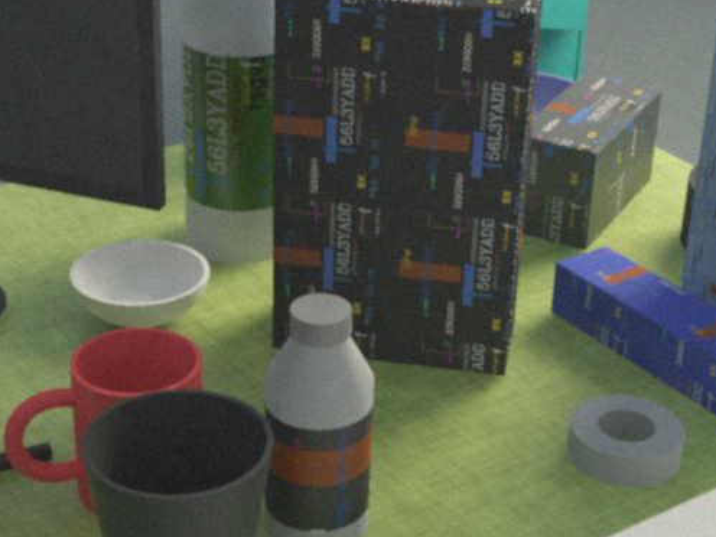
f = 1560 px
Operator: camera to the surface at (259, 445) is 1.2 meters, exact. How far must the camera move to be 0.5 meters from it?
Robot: 0.7 meters
